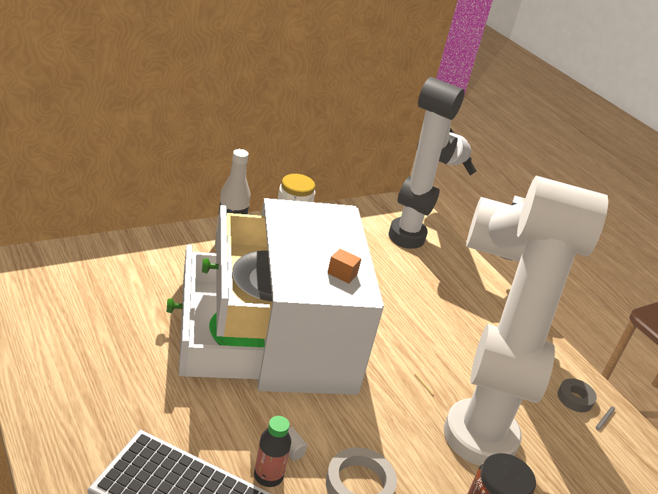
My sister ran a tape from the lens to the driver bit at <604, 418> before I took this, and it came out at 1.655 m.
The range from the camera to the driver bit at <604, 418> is 1.655 m.
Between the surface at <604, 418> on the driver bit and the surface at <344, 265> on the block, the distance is 0.662 m.
